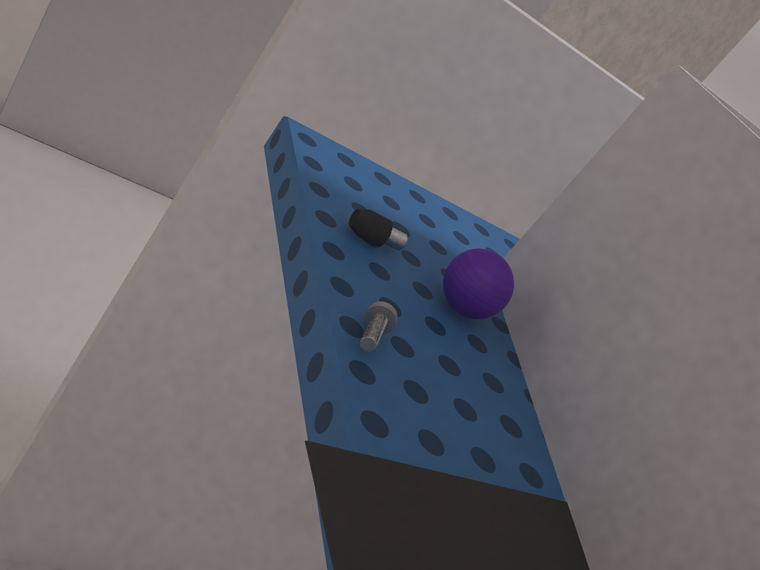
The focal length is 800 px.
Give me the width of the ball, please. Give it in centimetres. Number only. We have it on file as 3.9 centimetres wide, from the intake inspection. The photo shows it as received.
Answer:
3.9
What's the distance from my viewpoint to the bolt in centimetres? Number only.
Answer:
37.1
